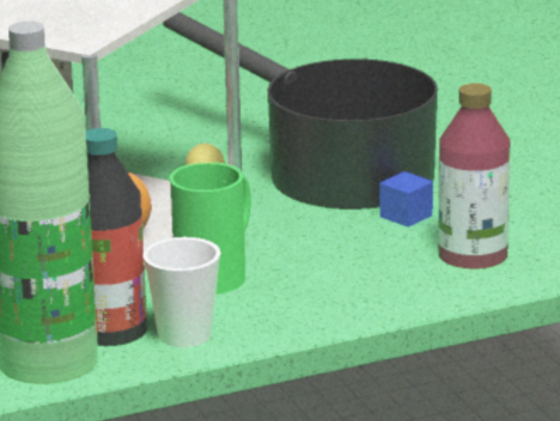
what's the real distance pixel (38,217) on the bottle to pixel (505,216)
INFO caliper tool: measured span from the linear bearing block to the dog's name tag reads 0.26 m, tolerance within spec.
0.48 m
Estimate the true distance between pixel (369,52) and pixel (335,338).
0.71 m
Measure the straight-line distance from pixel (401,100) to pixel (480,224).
0.29 m
